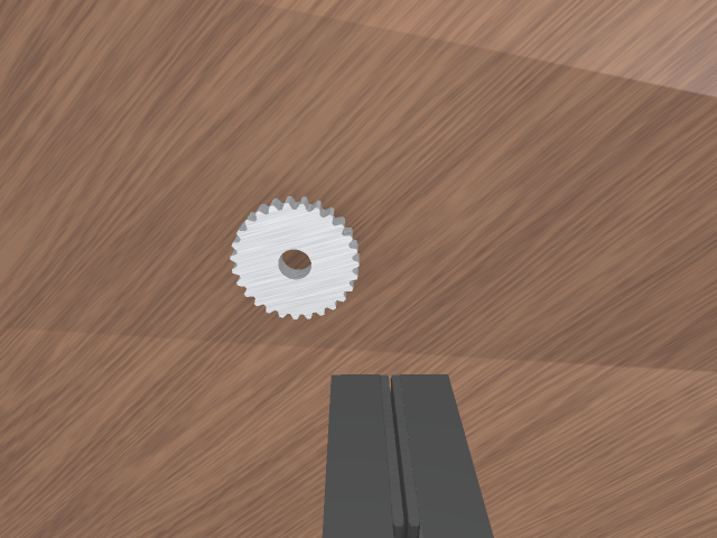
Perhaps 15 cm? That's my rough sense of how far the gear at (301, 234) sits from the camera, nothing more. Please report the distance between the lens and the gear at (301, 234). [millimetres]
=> 195 mm.
